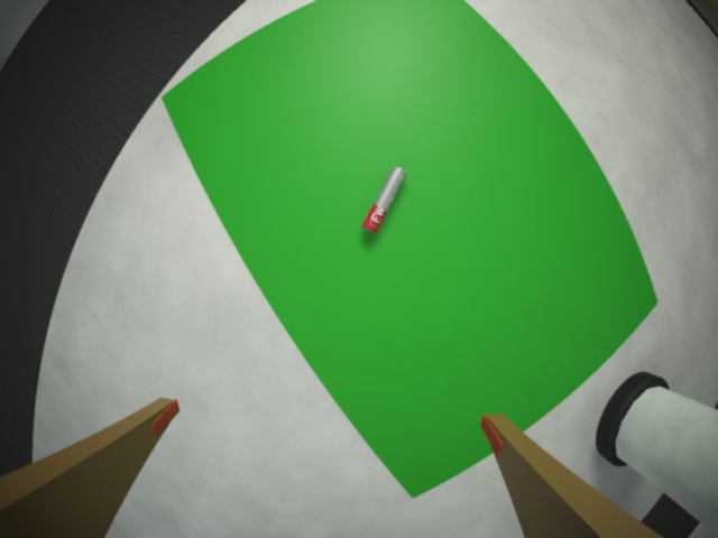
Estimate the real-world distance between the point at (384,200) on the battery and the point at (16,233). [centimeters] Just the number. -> 250.7
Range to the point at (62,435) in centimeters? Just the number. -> 20.8
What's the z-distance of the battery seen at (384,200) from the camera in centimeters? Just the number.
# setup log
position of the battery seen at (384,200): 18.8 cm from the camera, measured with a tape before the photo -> 18.8
